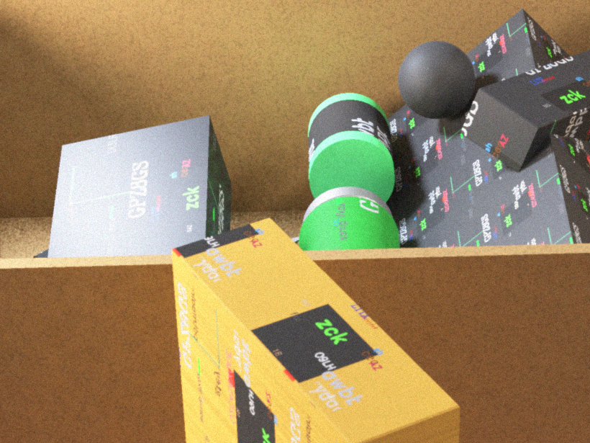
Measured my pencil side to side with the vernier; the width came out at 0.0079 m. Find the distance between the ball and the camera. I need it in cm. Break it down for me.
Actual size ≈ 5.5 cm
Edge pixels: (398, 79), (475, 79)
Size in pixels = 475 - 398 = 77 px
Focal length ≈ 2020 px
Depth = focal length · actual size / size in pixels = 2020 · 5.5 / 77 = 144.3 cm
